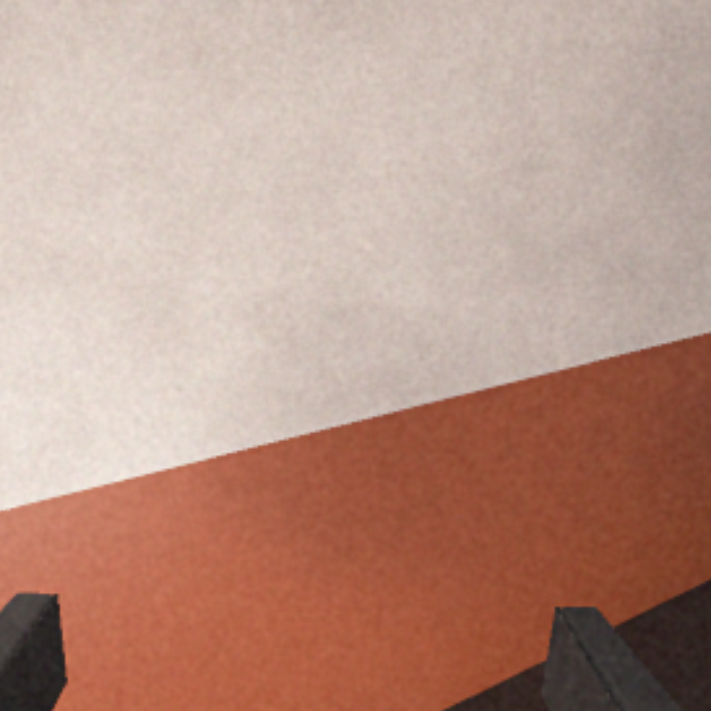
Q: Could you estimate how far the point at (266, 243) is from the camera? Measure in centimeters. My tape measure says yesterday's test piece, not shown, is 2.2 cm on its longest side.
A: 17 cm.
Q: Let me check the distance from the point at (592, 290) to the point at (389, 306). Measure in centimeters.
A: 5 cm.
